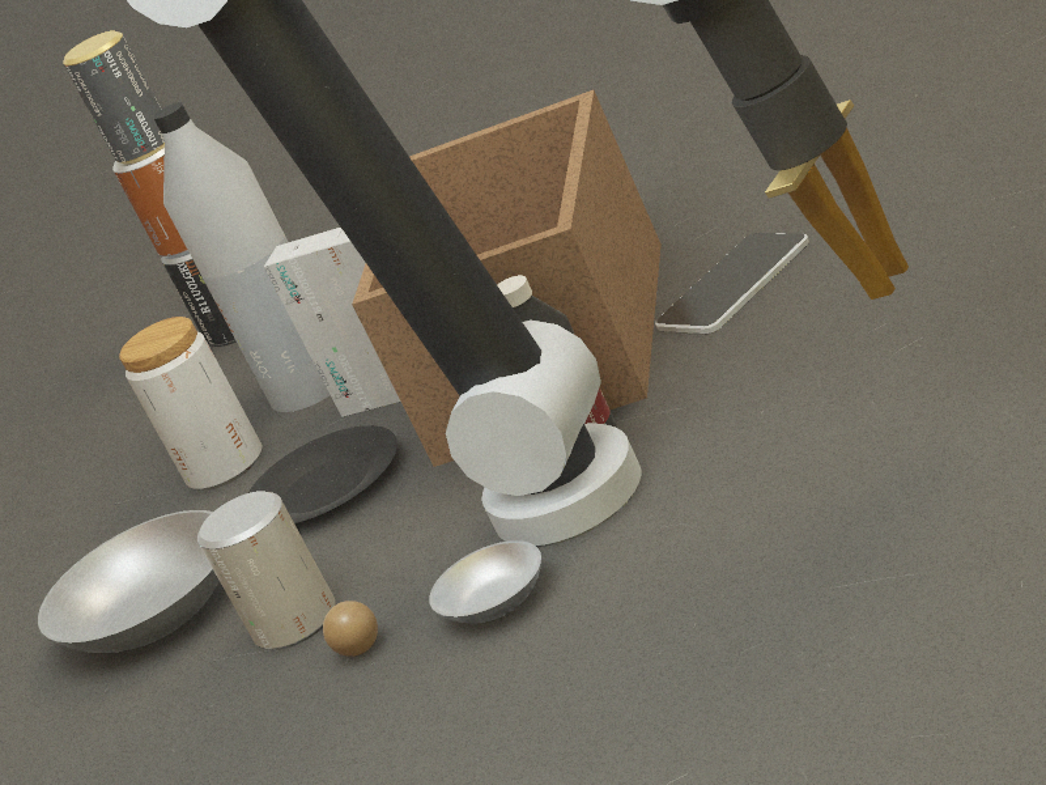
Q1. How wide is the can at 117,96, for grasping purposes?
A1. roughly 0.06 m

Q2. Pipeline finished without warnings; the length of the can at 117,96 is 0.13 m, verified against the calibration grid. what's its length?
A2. 0.13 m

